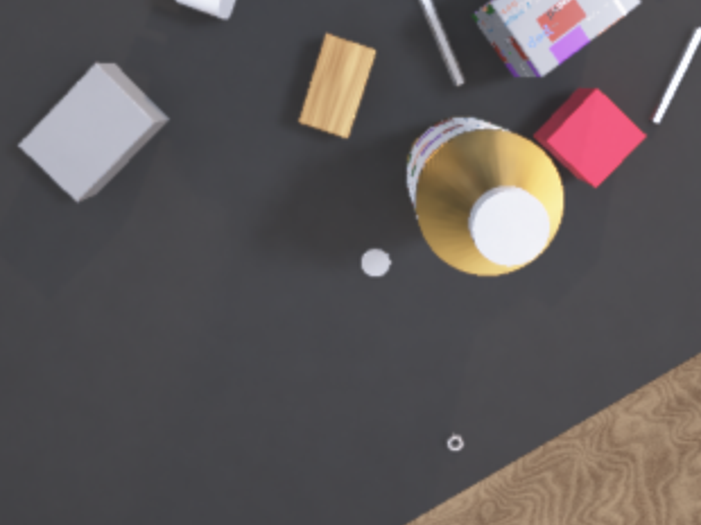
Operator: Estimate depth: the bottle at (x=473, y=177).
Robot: About 331 mm
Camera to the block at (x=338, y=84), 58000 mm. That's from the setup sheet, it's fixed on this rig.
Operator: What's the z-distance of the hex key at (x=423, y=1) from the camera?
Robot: About 460 mm
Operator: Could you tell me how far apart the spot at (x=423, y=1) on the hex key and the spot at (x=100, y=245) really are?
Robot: About 259 mm
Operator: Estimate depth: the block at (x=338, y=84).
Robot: Roughly 453 mm. The 58000 mm figure must have the wrong number or unit.
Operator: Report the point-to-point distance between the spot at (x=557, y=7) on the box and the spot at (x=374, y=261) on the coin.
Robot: About 194 mm
